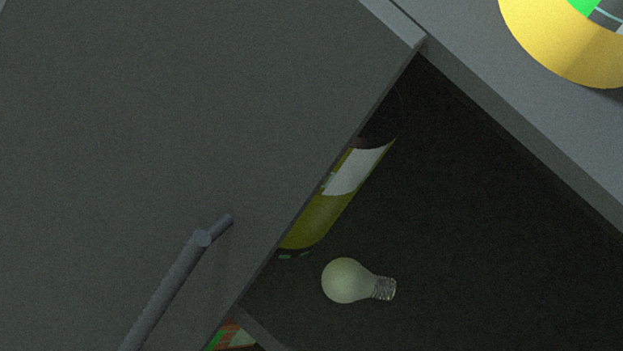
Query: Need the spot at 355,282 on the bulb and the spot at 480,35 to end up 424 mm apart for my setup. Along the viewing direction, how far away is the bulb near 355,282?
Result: Estimated at 1192 mm.
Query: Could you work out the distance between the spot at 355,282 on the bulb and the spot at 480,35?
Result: My estimate is 233 mm.
